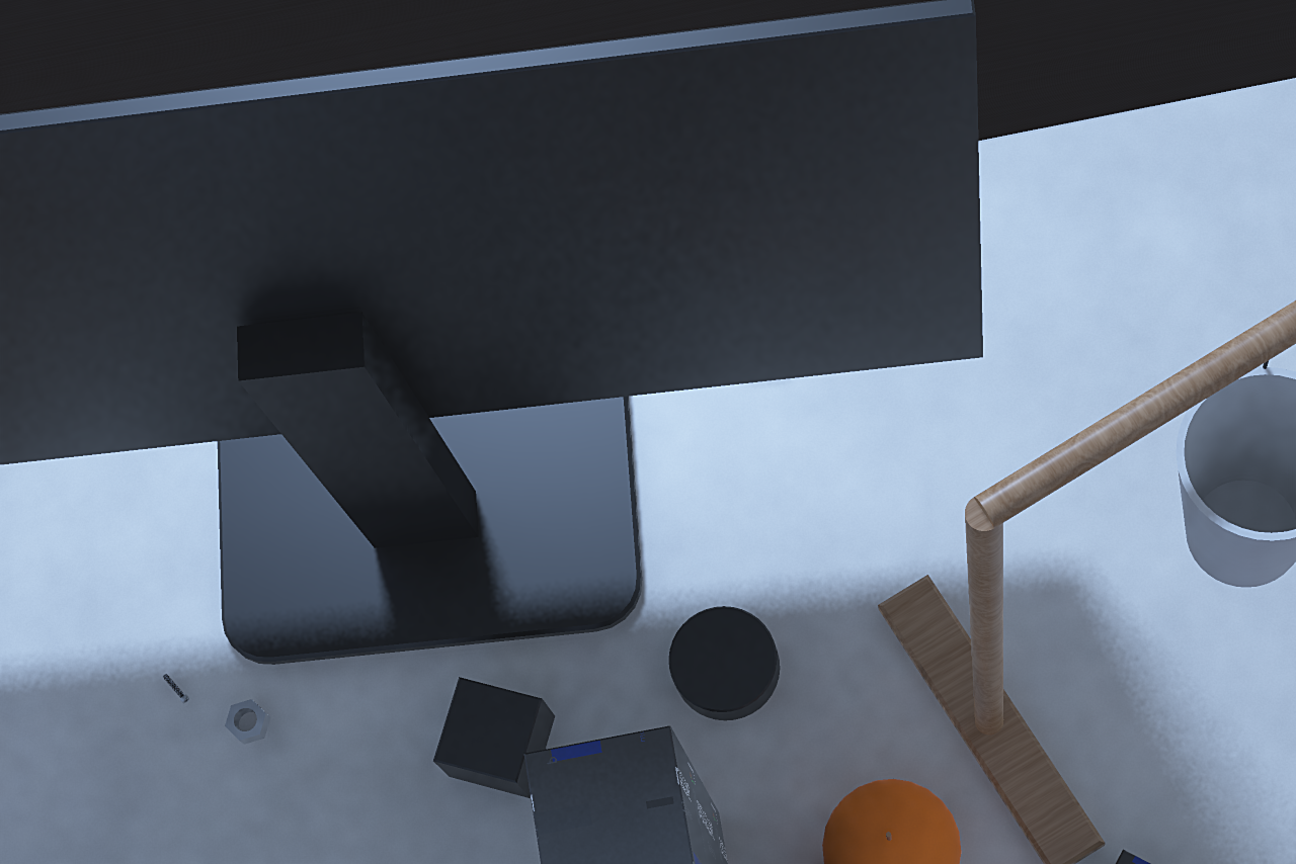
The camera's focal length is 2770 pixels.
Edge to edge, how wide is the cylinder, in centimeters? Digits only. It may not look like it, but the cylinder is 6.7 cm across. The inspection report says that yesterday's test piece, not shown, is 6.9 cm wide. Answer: 6.7
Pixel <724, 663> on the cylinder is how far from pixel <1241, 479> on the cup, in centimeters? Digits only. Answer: 40.7
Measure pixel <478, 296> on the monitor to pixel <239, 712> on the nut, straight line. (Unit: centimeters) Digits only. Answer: 42.8
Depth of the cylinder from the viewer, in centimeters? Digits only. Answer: 172.8
